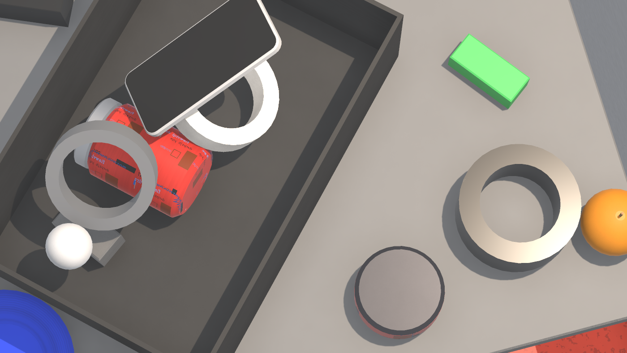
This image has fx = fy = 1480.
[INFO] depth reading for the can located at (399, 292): 4.6 ft
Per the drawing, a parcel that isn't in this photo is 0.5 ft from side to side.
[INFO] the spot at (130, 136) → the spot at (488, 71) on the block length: 1.2 ft
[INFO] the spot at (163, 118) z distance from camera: 4.4 ft
